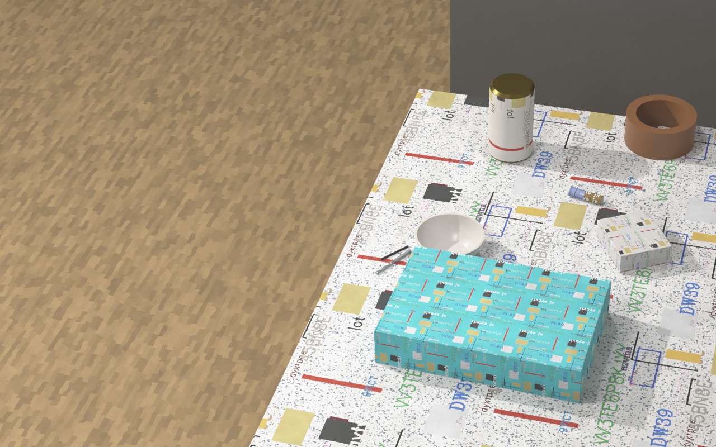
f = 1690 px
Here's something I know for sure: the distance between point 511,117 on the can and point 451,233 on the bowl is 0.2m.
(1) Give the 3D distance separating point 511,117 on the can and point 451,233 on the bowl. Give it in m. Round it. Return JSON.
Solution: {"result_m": 0.2}
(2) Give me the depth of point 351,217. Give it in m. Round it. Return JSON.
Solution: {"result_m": 3.7}
